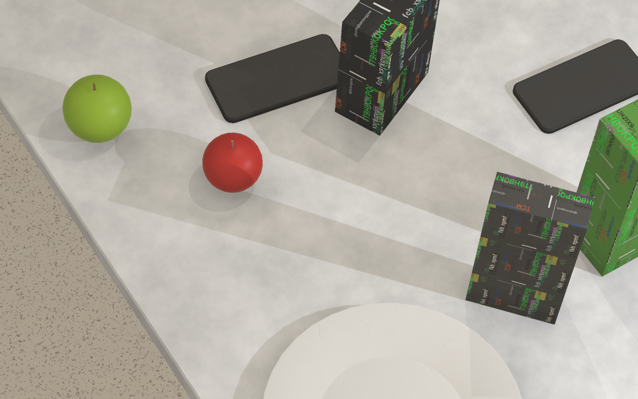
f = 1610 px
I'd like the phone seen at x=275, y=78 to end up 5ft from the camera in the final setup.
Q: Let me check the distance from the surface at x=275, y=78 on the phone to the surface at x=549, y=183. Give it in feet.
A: 1ft.
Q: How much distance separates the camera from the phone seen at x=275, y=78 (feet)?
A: 6ft.
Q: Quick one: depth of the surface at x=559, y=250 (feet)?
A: 5ft.
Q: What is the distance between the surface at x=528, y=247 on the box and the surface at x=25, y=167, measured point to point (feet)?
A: 4ft.
